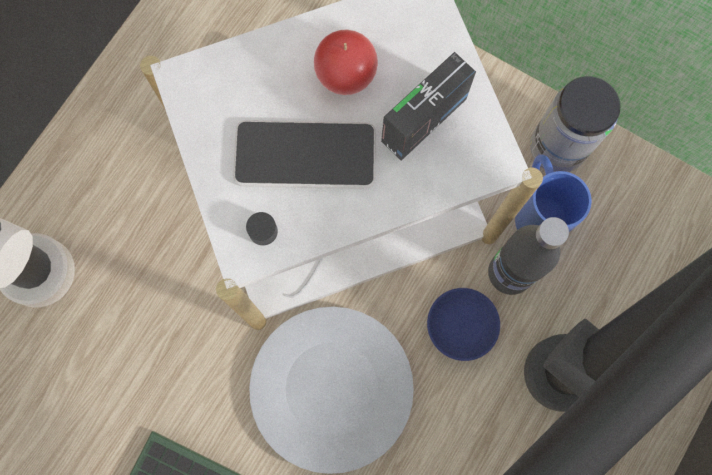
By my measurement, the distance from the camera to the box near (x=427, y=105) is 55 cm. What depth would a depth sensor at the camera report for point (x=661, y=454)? 73.7 cm
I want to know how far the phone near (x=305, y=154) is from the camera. 59 cm
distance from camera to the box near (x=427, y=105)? 55 cm
